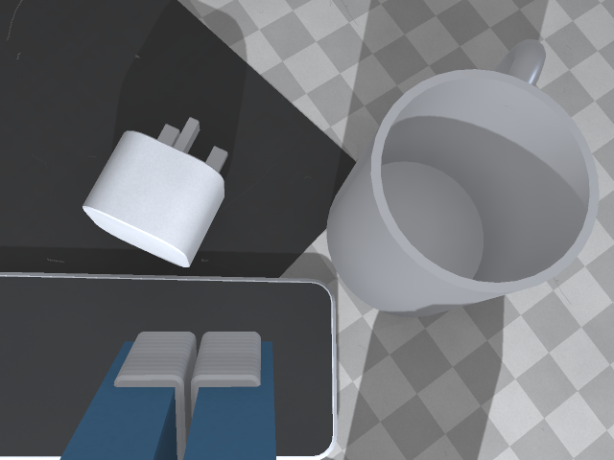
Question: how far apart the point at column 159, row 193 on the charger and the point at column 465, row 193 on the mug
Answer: 135 millimetres

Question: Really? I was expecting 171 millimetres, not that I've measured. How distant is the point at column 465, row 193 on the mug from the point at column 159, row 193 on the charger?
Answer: 135 millimetres

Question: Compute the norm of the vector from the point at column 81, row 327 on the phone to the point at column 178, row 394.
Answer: 166 millimetres

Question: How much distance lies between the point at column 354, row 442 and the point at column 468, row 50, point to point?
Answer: 186 millimetres

